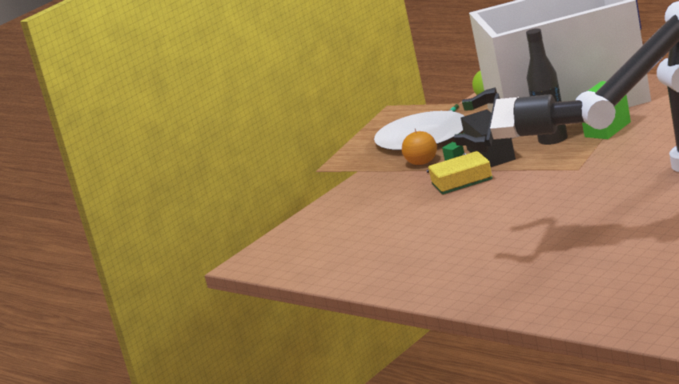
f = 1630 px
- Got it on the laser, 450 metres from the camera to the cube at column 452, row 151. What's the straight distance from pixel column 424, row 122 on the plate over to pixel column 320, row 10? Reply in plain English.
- Close to 0.37 metres.
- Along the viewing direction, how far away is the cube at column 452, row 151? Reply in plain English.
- About 3.26 metres, going by the photo. Is 450 metres a typo?
